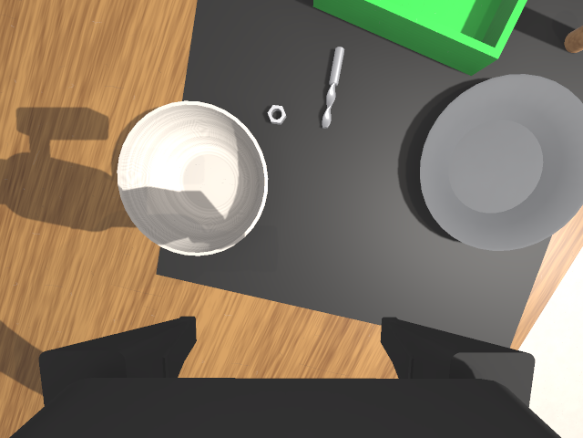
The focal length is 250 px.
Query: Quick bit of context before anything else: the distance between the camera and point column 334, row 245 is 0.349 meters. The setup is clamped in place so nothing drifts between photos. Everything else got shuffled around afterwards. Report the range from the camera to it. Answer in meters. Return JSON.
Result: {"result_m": 0.349}
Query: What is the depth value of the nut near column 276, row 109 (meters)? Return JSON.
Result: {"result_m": 0.32}
